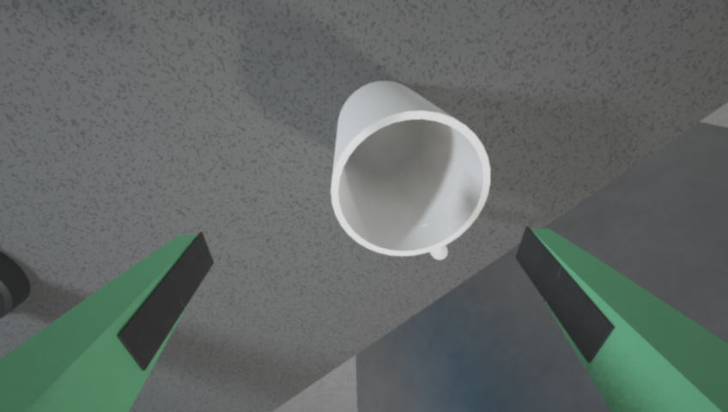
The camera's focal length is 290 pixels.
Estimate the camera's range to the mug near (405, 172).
213 millimetres
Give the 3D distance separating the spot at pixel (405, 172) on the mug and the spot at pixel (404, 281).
130 millimetres
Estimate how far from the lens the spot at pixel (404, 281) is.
294 millimetres
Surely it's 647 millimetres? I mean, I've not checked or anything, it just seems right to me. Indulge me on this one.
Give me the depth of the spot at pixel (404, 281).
294 millimetres
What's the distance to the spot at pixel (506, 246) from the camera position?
279 millimetres
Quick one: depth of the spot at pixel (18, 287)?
258 millimetres
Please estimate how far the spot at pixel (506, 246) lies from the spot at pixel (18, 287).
453 millimetres
